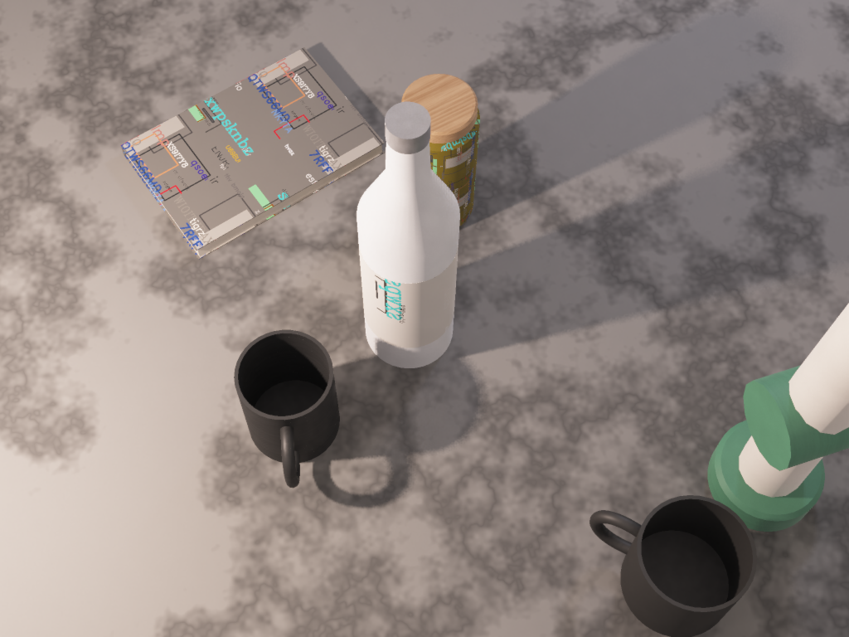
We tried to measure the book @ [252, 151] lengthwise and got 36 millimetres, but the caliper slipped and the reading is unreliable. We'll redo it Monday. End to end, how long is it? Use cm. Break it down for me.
Distance ≈ 113.0 cm
Endpoints: (158, 203), (344, 96)
Size in pixels = √((344 - 158)² + (203 - 96)²) = 215 px
Focal length ≈ 1220 px
True size = distance × size in pixels / focal length = 113.0 × 215 / 1220 = 19.9 cm
